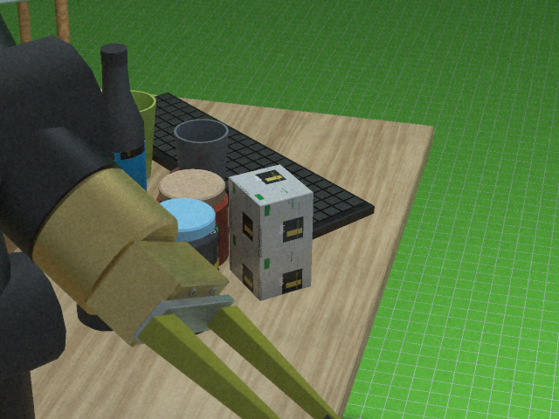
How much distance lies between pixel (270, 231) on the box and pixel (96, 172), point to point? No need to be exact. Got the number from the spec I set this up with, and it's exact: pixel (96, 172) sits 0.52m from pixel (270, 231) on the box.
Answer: 0.52m
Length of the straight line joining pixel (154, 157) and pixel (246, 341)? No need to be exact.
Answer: approx. 0.76m
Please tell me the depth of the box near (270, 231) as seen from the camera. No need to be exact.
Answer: approx. 1.06m
